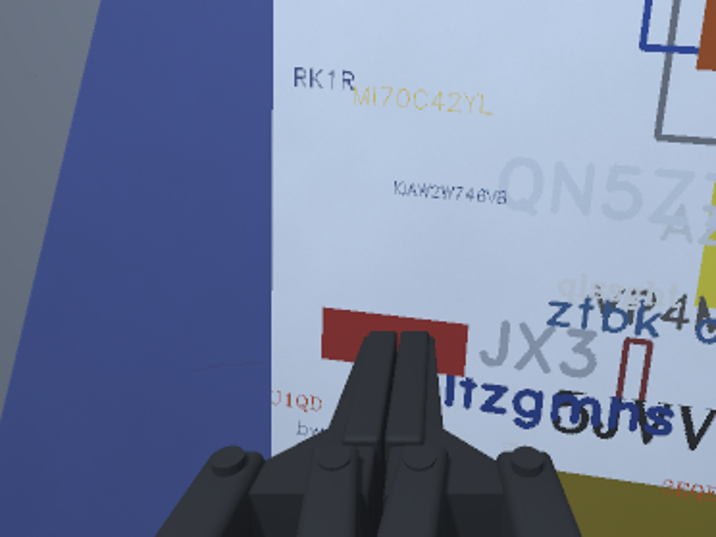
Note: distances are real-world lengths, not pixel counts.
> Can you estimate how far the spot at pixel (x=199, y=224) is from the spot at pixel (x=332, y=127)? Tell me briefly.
About 0.047 m apart.
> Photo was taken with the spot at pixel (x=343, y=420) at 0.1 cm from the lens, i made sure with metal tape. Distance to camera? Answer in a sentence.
About 0.101 m, going by the photo. Is 0.1 cm a typo?
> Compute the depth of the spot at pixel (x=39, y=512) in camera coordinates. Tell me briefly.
Depth: 0.217 m.
